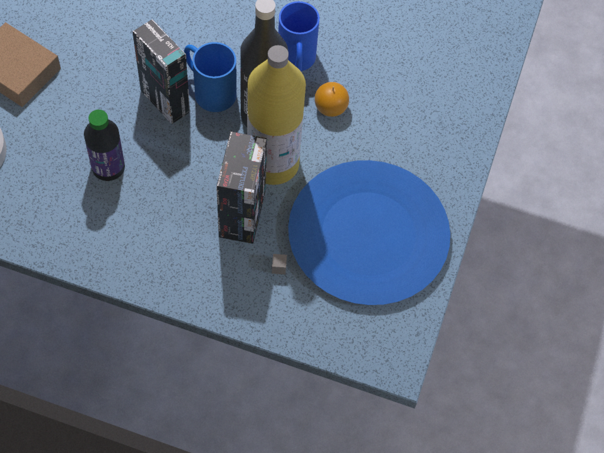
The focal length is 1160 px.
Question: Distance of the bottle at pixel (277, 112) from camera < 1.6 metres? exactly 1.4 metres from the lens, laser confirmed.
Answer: Yes.

